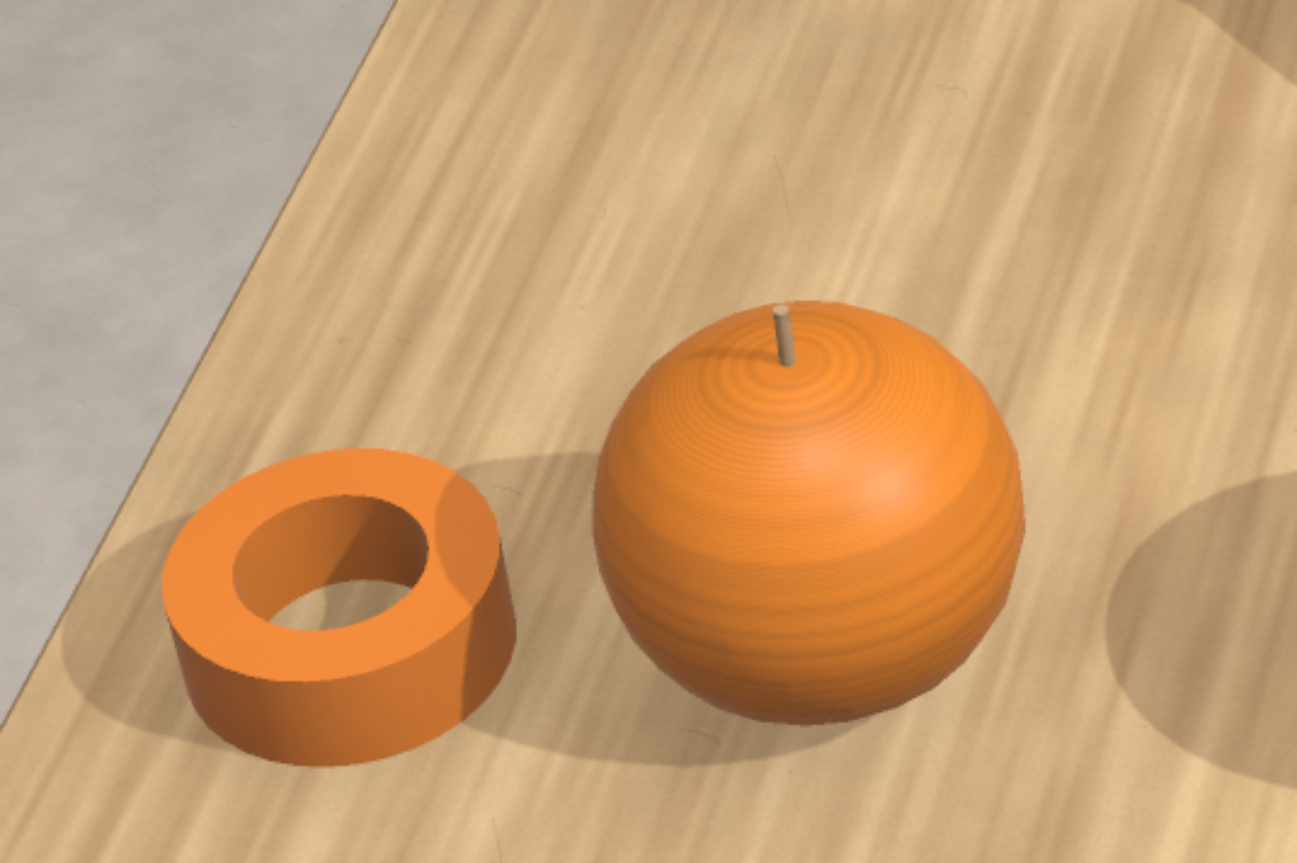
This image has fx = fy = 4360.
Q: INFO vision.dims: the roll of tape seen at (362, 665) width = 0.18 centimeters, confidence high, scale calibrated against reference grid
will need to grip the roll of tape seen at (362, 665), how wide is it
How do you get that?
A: 0.18 centimeters can't be right, so I'll go by the picture.
Distance ≈ 69.2 cm
Edges: (176, 640), (504, 575)
Span in the image = sqrt((504 - 176)^2 + (640 - 575)^2) = 334 px
Physical span = distance * span in the image / focal length = 69.2 * 334 / 4360 = 5.3 cm
